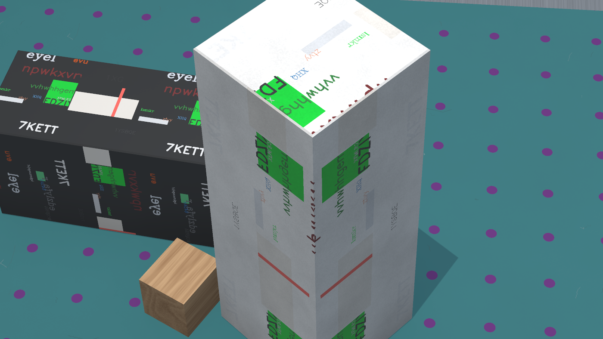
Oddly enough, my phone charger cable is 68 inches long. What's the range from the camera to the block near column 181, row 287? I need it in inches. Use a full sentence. The depth at the block near column 181, row 287 is 30.2 inches.
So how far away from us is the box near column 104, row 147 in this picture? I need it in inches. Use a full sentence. In camera coordinates, the box near column 104, row 147 has a depth of 30.6 inches.
